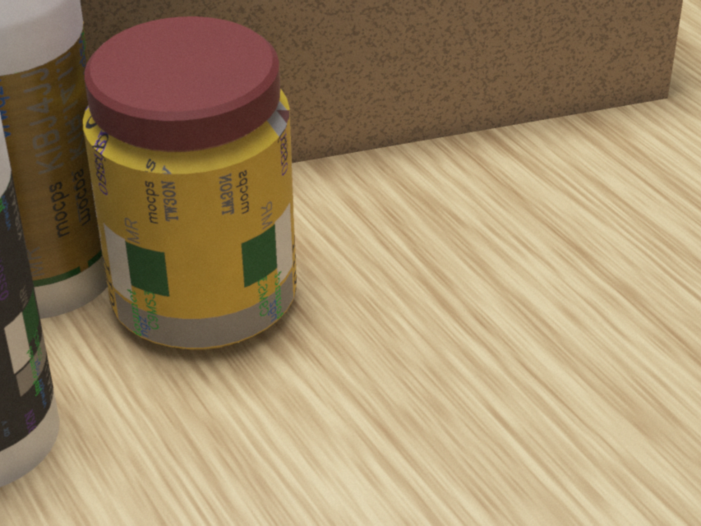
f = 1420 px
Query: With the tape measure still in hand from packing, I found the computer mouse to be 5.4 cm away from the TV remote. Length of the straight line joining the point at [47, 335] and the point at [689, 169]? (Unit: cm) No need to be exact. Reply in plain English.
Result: A straight line from the point at [47, 335] to the point at [689, 169] would be 26 cm long.
